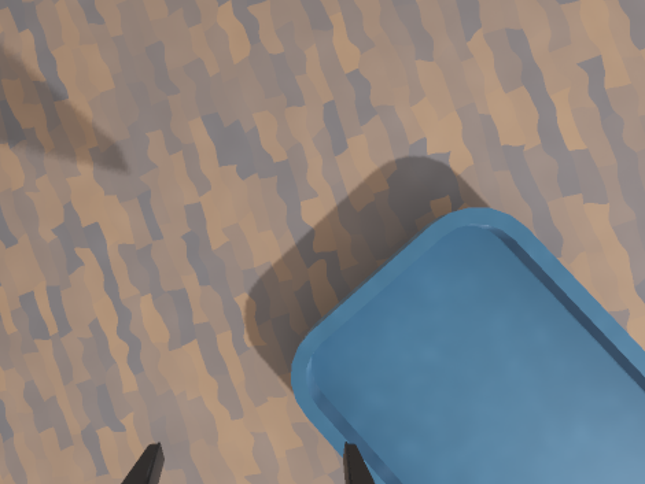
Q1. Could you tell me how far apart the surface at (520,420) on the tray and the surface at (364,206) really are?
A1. Around 12.1 cm, point to point.

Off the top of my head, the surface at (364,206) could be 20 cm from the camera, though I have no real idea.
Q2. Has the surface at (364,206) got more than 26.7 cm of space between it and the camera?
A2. No

